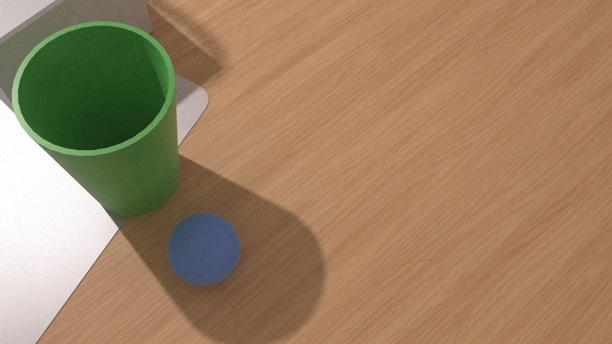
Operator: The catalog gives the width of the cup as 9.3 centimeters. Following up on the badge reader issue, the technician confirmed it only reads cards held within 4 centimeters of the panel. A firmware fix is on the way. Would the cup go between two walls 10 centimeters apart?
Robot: Yes
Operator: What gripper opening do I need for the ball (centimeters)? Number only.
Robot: 3.5
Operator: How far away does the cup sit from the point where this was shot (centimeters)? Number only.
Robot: 34.4
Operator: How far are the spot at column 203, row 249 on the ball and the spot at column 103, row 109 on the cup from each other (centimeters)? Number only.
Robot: 9.6
